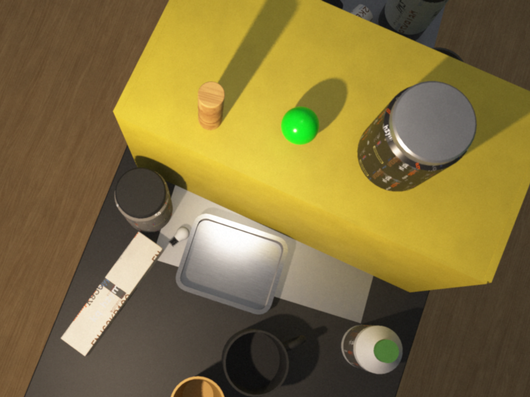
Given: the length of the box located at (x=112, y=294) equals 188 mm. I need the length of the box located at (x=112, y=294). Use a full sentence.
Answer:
The longest visible dimension of the box located at (x=112, y=294) is 188 mm.
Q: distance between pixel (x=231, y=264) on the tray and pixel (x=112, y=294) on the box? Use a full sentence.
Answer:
A string stretched from pixel (x=231, y=264) on the tray to pixel (x=112, y=294) on the box would measure 183 mm.
